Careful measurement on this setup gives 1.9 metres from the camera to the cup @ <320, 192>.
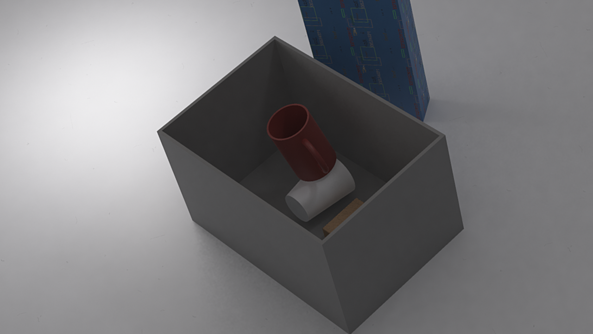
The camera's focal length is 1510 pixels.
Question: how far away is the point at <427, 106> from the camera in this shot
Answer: 2.03 metres.

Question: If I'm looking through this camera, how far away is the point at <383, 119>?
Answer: 1.84 metres.

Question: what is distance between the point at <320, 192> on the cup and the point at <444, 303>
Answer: 0.22 metres.

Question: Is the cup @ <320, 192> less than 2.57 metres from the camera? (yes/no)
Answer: Yes.

